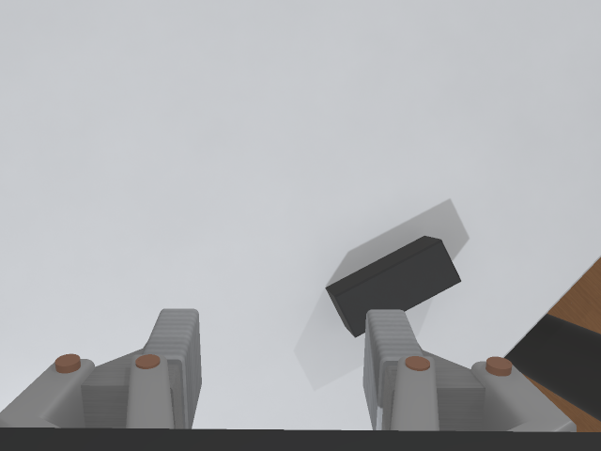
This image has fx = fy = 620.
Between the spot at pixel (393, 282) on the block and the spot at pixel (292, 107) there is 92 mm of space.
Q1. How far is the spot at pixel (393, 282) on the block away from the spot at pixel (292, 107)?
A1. 92 mm

